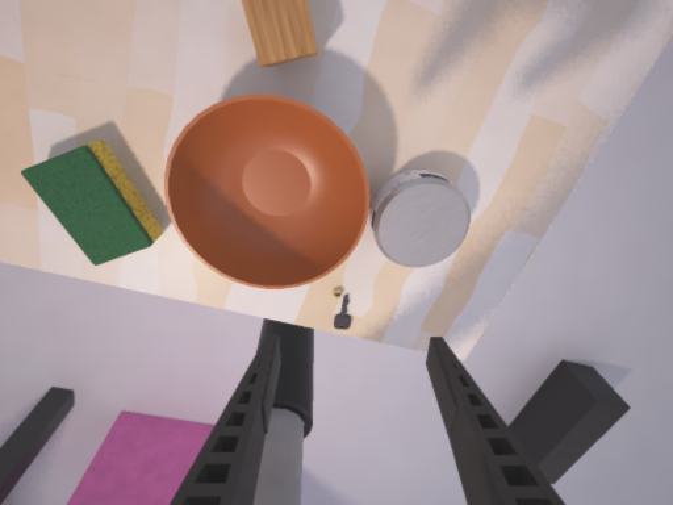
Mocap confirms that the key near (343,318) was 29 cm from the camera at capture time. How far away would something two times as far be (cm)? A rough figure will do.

58 cm

